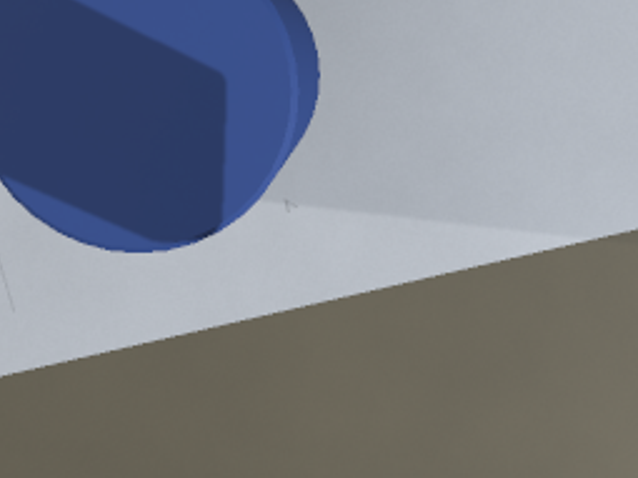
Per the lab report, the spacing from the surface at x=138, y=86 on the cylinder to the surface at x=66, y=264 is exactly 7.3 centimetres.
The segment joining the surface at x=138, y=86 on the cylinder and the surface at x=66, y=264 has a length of 7.3 centimetres.
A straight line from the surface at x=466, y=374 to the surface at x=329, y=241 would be 3.8 centimetres long.
